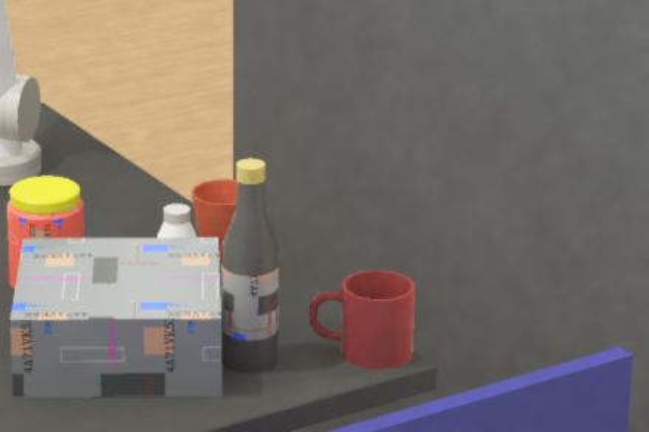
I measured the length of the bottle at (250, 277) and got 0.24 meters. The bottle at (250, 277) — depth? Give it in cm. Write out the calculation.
Physical span ≈ 24.0 cm (given)
Opposite edges: (250, 159), (250, 372)
Span in pixels = 372 - 159 = 213 px
Focal length ≈ 2340 px
Depth = focal length * physical span / span in pixels = 2340 * 24.0 / 213 = 263.7 cm
